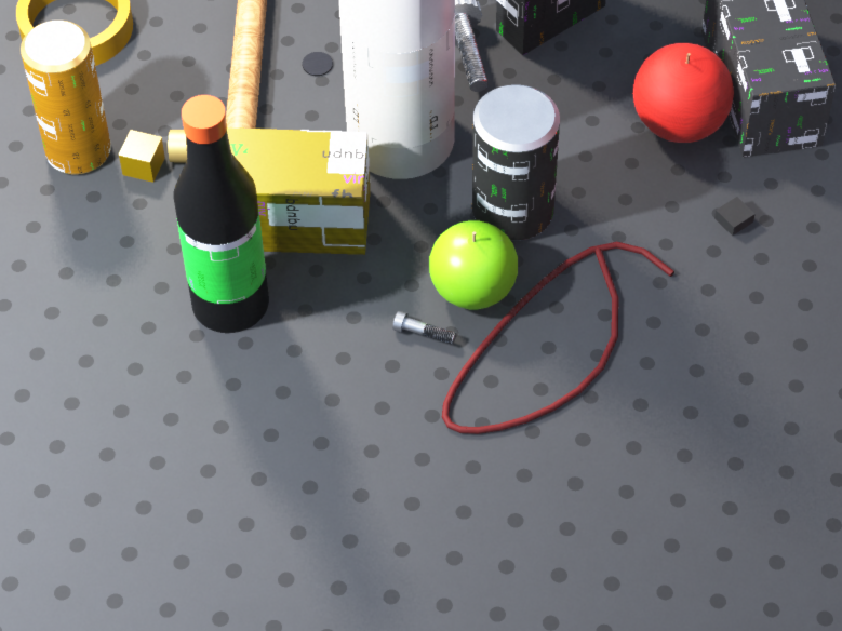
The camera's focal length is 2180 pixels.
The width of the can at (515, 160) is 0.06 m.
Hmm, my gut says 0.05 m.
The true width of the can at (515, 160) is 0.06 m.
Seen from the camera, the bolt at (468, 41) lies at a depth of 1.83 m.
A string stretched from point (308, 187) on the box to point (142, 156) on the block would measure 0.16 m.
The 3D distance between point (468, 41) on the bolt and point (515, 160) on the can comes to 0.21 m.
